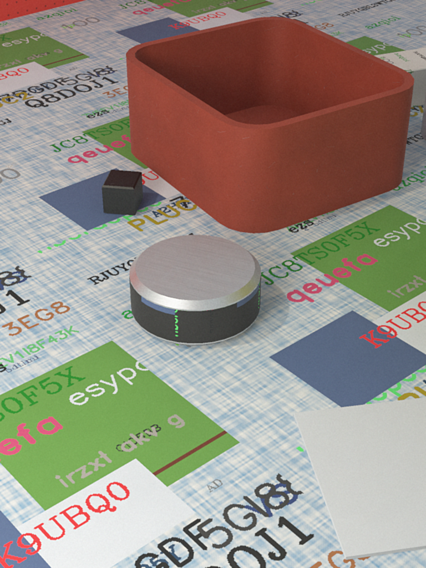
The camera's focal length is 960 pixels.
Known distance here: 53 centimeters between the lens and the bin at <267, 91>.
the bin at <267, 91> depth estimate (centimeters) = 53
